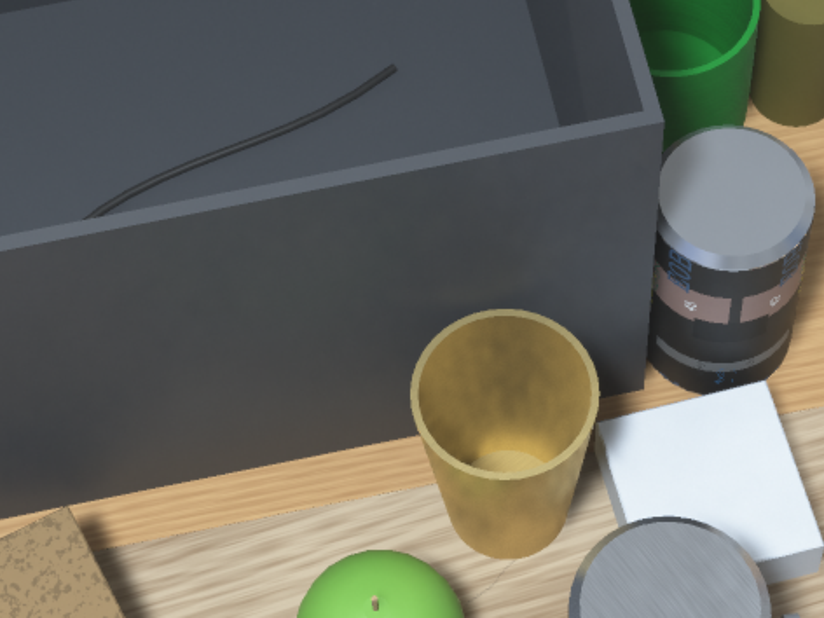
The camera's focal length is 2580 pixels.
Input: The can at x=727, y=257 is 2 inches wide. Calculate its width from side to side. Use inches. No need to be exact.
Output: 2
